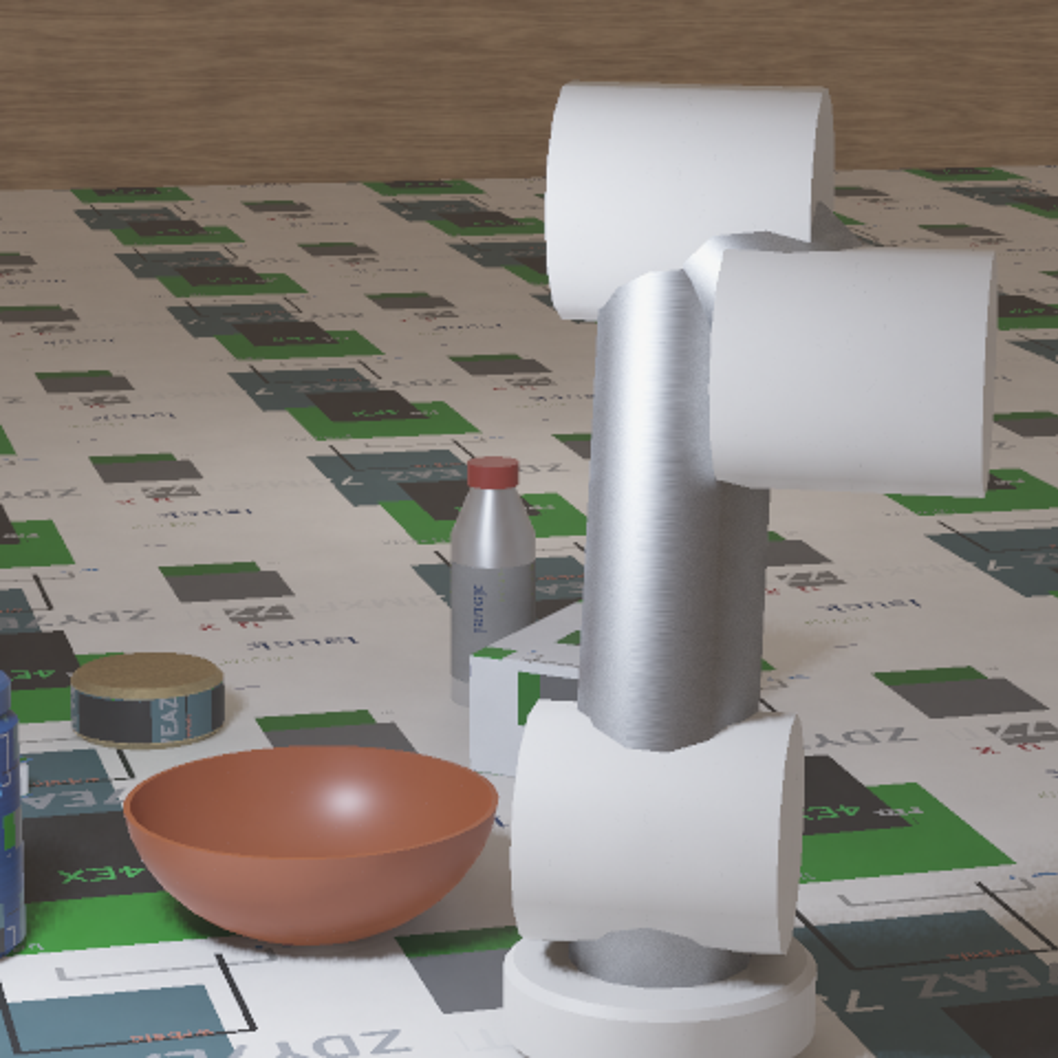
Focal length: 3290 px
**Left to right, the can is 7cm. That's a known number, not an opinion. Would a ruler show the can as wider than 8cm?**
no

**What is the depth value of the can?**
~152cm

